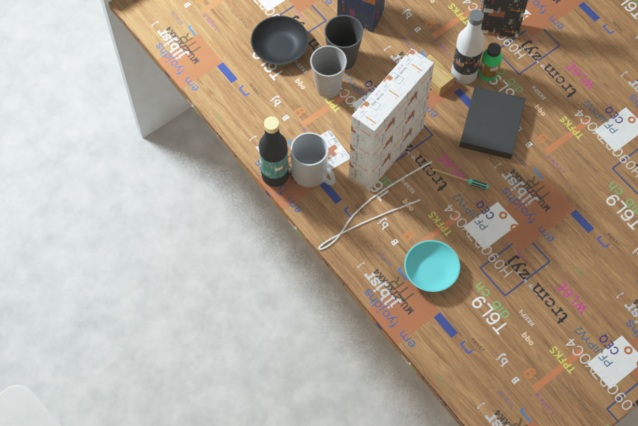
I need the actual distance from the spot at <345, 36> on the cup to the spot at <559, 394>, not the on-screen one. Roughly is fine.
93 centimetres
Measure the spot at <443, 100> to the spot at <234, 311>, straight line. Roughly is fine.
88 centimetres
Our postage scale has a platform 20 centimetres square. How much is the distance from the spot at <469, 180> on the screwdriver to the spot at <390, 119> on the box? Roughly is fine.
30 centimetres
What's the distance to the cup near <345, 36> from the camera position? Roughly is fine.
266 centimetres
